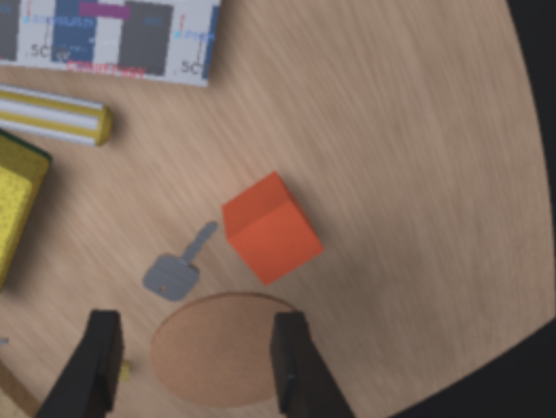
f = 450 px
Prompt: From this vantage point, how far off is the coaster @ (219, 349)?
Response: 26.5 cm.

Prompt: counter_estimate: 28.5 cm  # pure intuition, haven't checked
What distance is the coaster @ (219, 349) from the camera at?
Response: 26.5 cm.

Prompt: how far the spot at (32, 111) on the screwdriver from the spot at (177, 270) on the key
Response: 11.3 cm.

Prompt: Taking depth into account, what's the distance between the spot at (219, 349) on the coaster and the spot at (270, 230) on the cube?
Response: 10.8 cm.

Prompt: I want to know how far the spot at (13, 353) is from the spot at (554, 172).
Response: 137 cm.

